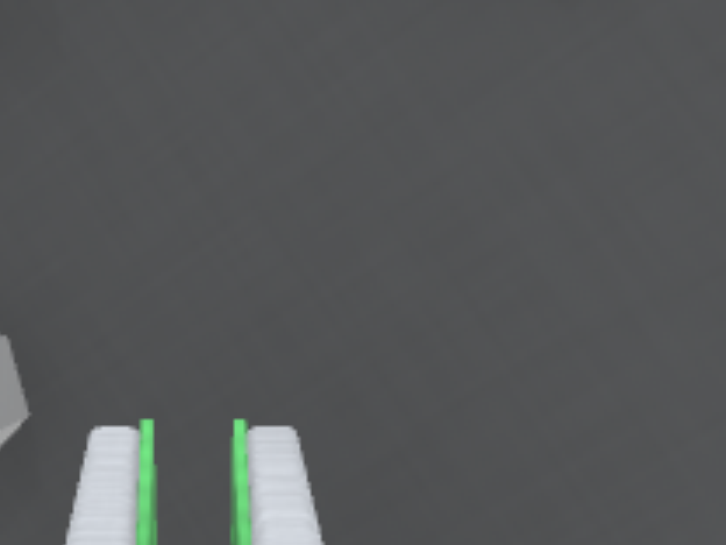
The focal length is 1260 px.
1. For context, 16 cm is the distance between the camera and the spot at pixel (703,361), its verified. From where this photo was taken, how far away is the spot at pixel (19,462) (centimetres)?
17.6
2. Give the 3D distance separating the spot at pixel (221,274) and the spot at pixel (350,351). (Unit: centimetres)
2
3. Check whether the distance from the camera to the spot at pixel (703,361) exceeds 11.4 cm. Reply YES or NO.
YES
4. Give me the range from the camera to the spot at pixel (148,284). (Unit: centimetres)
17
